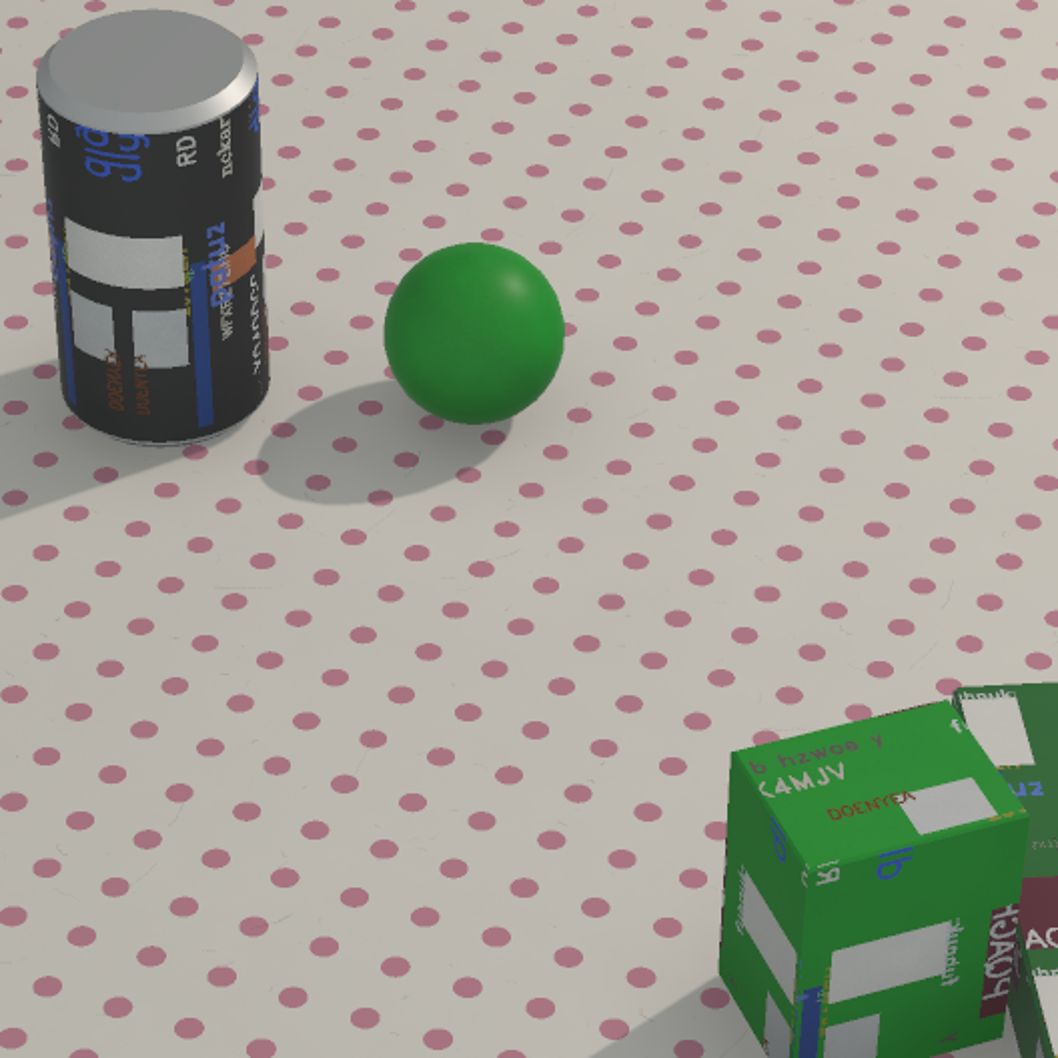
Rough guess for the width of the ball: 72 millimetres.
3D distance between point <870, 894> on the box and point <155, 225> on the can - 331 millimetres.
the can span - 133 millimetres.
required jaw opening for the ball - 55 millimetres.
